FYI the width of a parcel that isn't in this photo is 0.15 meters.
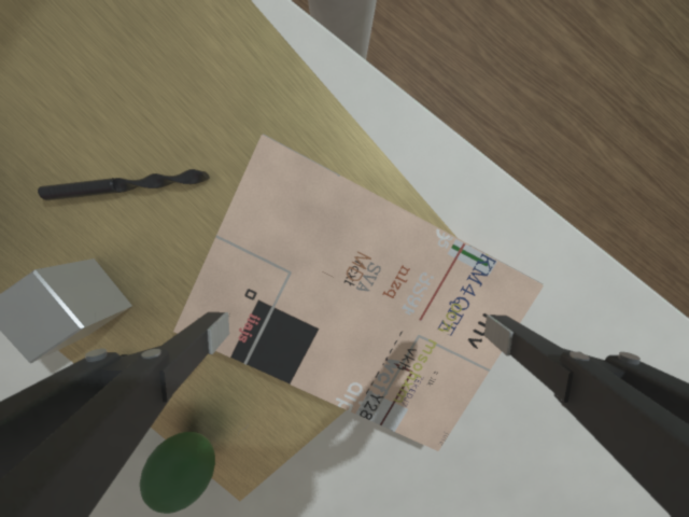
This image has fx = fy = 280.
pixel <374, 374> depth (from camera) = 0.174 meters
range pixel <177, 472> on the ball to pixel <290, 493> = 0.085 meters
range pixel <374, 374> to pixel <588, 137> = 1.332 meters
